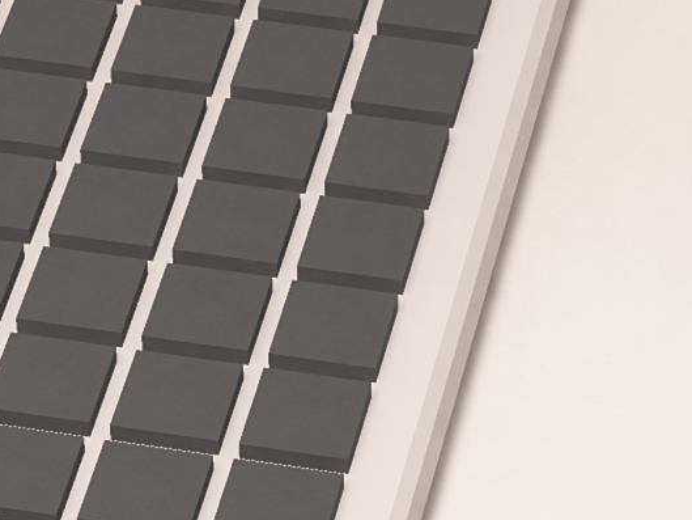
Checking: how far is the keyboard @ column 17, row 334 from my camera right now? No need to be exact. 75 centimetres
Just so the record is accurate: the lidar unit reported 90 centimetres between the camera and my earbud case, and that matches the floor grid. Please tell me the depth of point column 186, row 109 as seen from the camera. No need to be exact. 79 centimetres
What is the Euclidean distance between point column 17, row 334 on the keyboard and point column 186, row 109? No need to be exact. 5 centimetres
